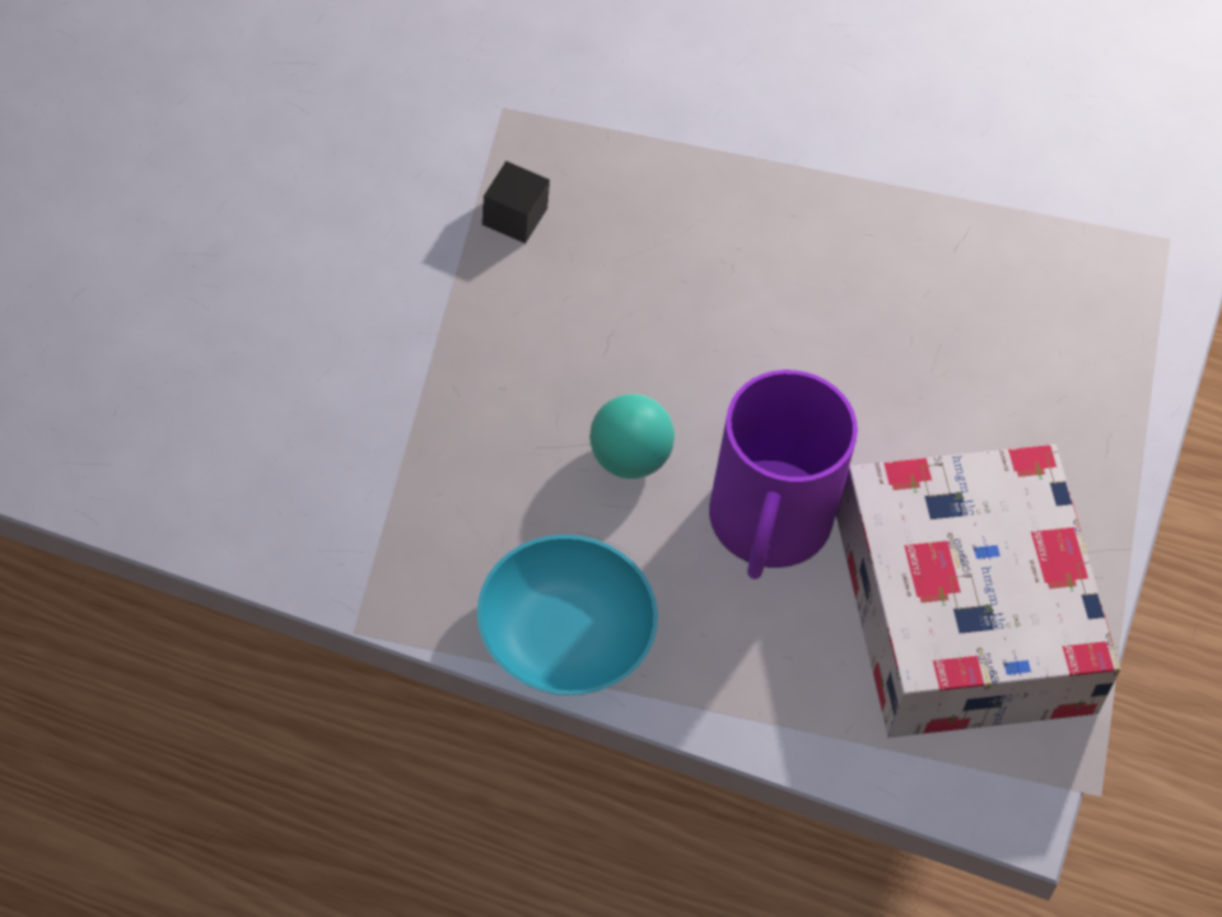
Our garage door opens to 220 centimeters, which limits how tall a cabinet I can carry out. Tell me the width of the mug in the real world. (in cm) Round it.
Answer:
Roughly 8 centimeters.
